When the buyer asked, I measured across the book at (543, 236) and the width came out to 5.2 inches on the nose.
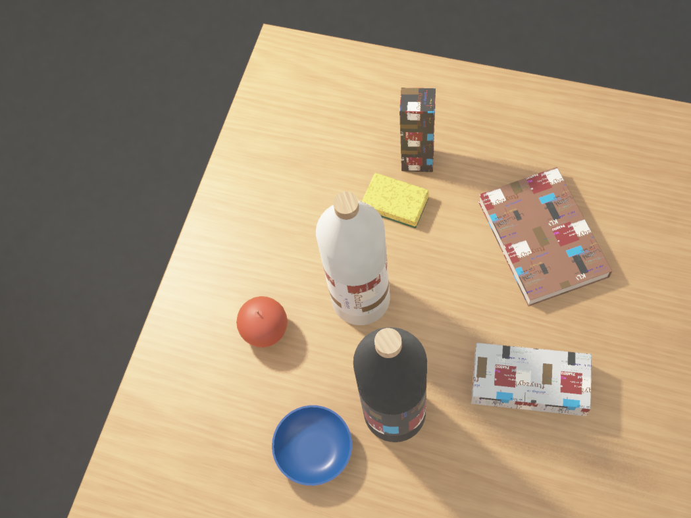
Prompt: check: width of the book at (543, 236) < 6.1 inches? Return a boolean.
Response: true

